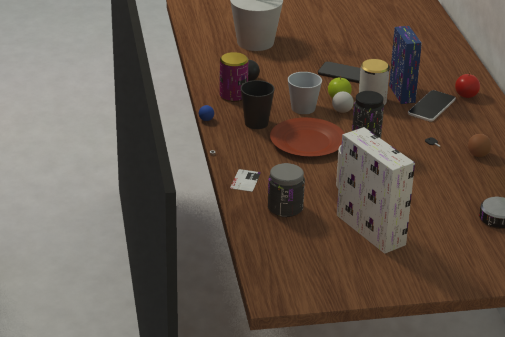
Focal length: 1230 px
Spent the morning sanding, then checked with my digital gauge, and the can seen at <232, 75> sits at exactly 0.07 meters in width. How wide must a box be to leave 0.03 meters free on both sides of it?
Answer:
0.13 meters
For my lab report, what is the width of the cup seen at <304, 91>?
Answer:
0.07 meters
